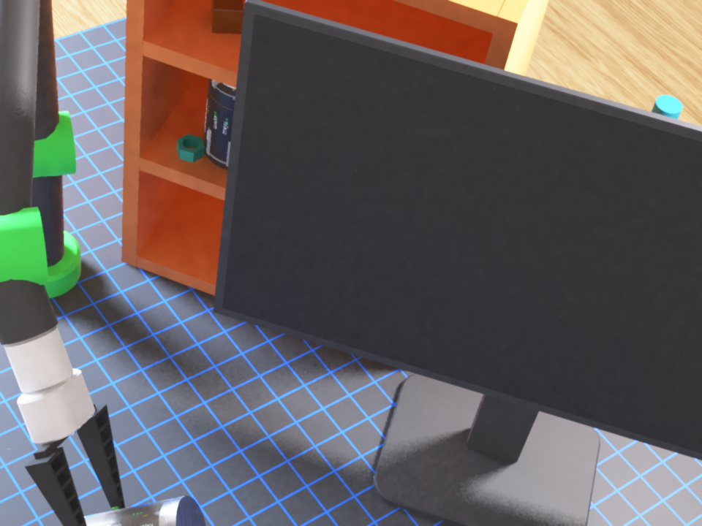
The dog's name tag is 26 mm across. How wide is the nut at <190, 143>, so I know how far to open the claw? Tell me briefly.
It's about 28 mm across.
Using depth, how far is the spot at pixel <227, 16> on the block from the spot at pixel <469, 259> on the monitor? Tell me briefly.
Somewhere around 332 mm.
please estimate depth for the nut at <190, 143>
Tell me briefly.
About 1358 mm from the camera.
